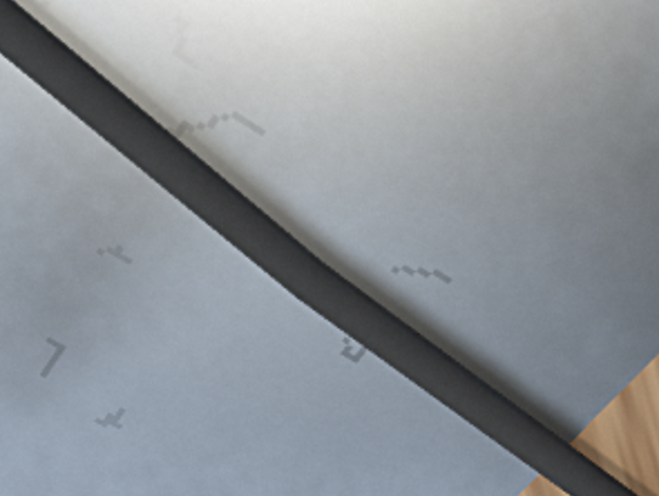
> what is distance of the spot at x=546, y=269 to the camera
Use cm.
11.9
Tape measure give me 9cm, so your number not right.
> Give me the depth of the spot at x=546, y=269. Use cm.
9
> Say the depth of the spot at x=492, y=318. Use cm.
9.2
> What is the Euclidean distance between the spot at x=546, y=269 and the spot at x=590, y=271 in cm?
0.3
